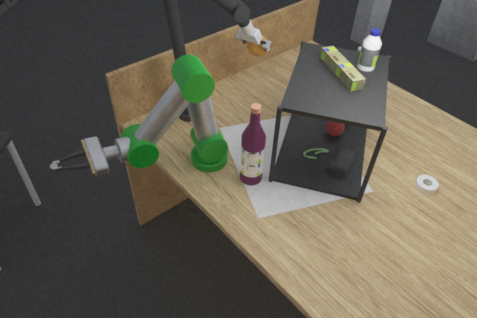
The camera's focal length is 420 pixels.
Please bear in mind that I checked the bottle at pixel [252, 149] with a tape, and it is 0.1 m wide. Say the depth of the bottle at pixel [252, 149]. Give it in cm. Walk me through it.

Real size ≈ 10.0 cm (your figure)
Opposite edges: (241, 143), (265, 145)
Apparent size = √((265 - 241)² + (145 - 143)²) = 24 px
Depth = focal length · real size / apparent size = 420 · 10.0 / 24 = 175.0 cm
